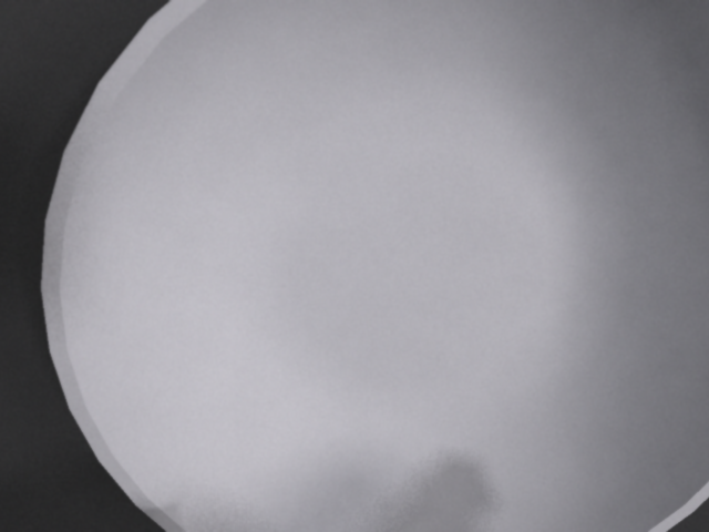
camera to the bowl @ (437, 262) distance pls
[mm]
140

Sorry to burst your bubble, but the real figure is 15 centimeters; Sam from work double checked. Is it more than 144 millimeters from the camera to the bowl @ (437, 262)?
yes

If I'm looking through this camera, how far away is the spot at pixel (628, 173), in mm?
138

